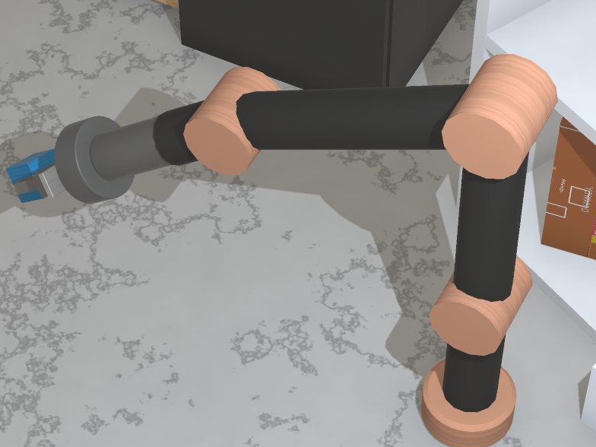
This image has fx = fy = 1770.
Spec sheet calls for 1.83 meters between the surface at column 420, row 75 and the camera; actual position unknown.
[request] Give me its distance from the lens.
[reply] Around 1.77 meters.
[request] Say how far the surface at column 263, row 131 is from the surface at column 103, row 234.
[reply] 0.32 meters or so.
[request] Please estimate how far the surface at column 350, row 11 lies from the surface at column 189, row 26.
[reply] They're about 0.2 meters apart.
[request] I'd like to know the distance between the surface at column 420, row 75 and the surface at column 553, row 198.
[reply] They're about 0.27 meters apart.
